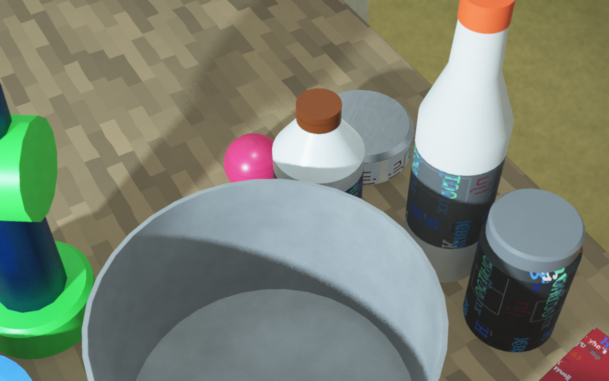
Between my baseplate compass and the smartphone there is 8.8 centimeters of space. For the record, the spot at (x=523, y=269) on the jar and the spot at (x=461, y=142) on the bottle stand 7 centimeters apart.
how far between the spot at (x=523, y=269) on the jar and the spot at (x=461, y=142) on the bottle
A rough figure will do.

7 centimeters.

